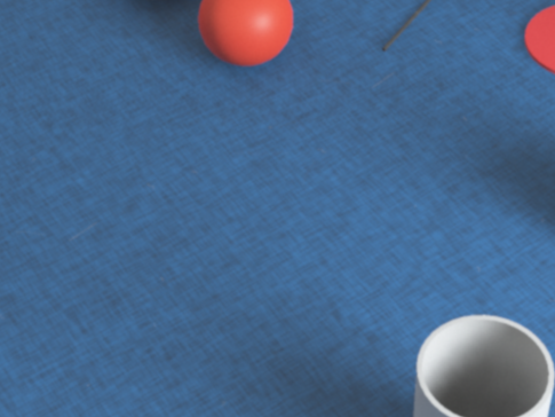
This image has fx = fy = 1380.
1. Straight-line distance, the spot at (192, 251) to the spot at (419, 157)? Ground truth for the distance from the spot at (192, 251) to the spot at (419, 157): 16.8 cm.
16.8 cm, going by the figure you gave.
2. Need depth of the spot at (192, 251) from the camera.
Depth: 87.6 cm.
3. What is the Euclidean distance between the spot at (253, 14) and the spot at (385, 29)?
11.6 cm
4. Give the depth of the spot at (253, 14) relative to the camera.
That's 94.5 cm.
